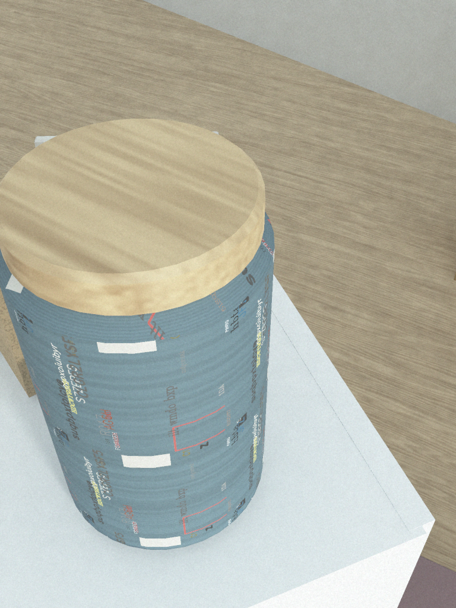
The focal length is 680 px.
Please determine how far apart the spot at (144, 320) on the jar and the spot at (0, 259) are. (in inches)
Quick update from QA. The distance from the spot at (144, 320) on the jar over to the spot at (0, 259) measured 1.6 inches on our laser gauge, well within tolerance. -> It's 1.6 inches.
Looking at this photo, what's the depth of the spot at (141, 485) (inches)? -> That's 7.1 inches.
